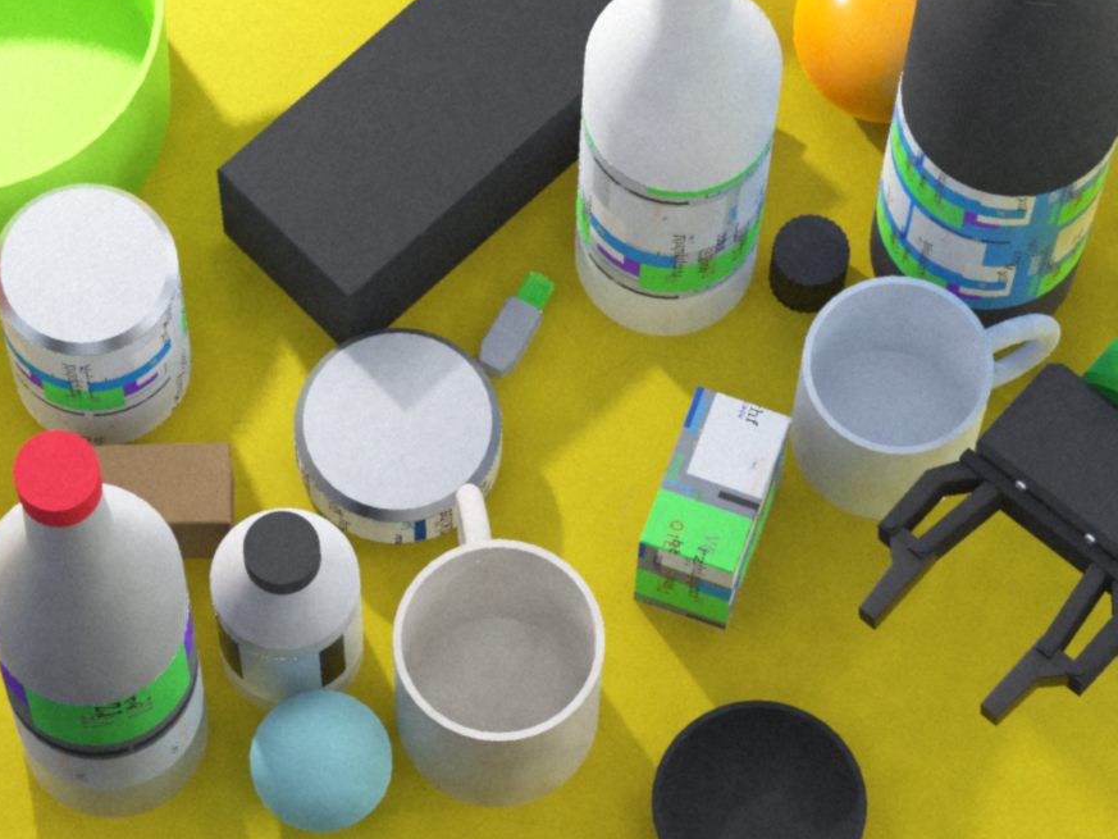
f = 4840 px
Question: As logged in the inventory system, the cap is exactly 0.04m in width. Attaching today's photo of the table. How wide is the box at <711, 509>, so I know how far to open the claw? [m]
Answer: 0.06m

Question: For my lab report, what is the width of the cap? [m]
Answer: 0.04m

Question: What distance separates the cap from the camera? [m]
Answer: 2.57m.

